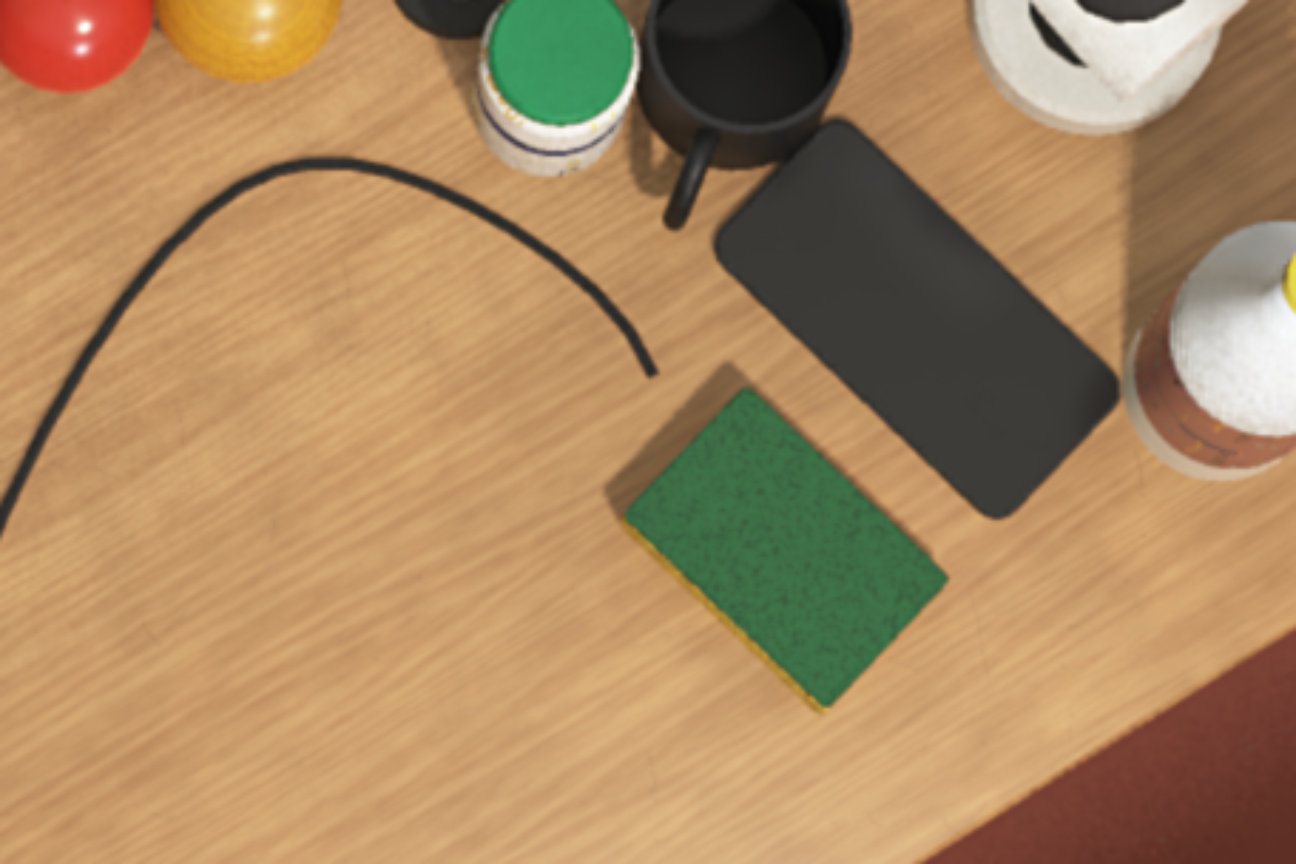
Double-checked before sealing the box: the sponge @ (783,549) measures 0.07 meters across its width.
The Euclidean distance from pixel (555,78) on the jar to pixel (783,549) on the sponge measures 0.2 meters.
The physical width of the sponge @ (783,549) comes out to 0.07 meters.
